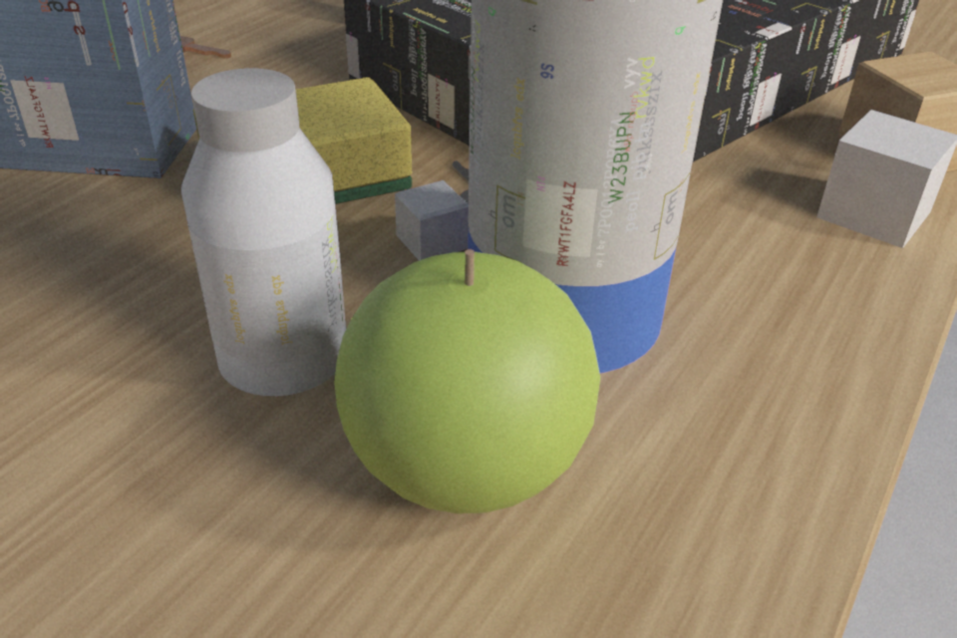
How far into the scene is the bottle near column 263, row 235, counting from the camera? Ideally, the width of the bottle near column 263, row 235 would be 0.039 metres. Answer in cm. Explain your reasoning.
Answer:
Real size ~ 4.5 cm
Edges: (193, 245), (335, 217)
Apparent size = sqrt((335 - 193)**2 + (245 - 217)**2) = 145 px
Focal length ~ 910 px
Distance from the camera = focal length * real size / apparent size = 910 * 4.5 / 145 = 28.2 cm
